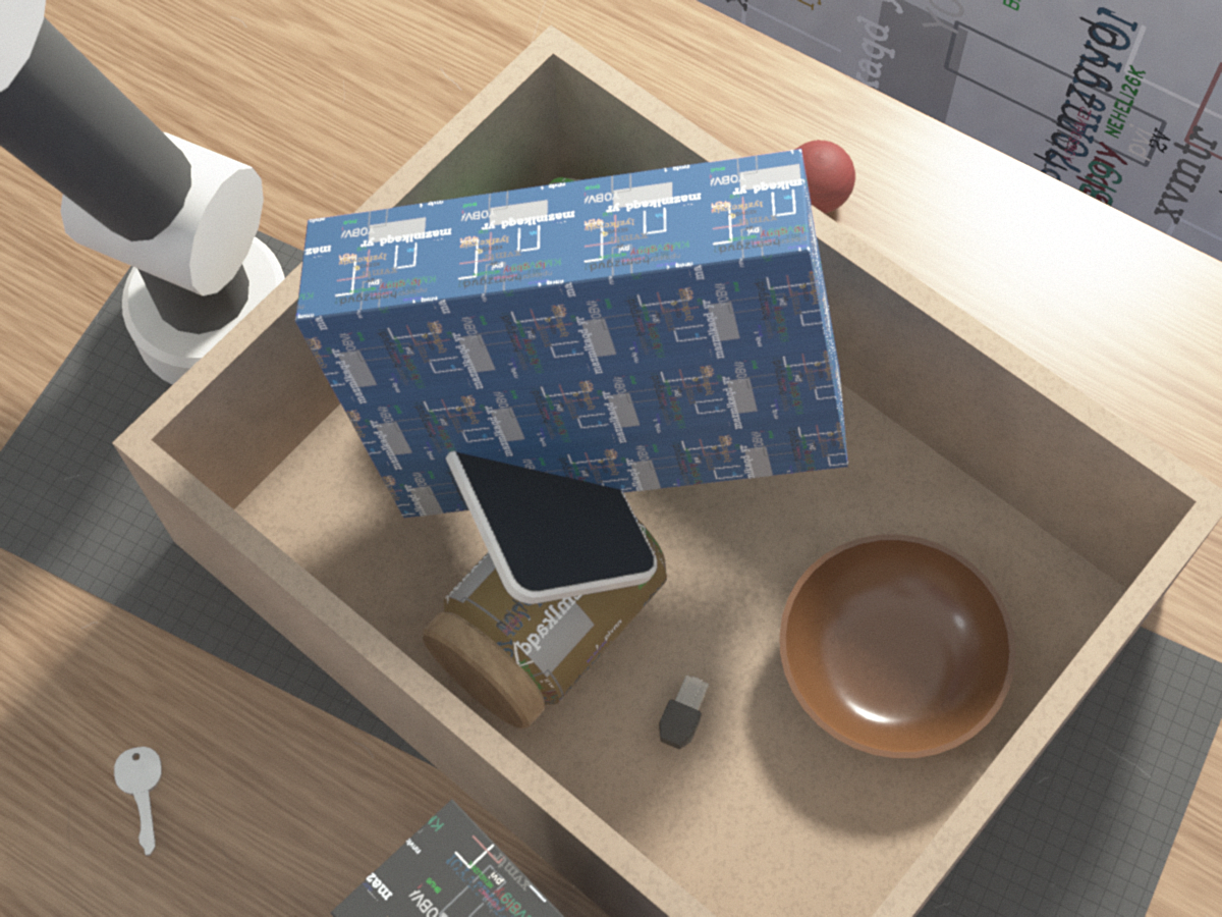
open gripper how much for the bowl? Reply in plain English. For the bowl, the width is 11.2 cm.
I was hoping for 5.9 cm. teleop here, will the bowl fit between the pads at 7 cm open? no
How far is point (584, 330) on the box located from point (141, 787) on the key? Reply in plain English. The segment joining point (584, 330) on the box and point (141, 787) on the key has a length of 32.5 cm.
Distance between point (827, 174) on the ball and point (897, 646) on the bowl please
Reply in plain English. As the crow flies, point (827, 174) on the ball to point (897, 646) on the bowl is 25.6 cm.
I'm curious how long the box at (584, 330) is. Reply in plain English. The longest visible dimension of the box at (584, 330) is 21.4 cm.
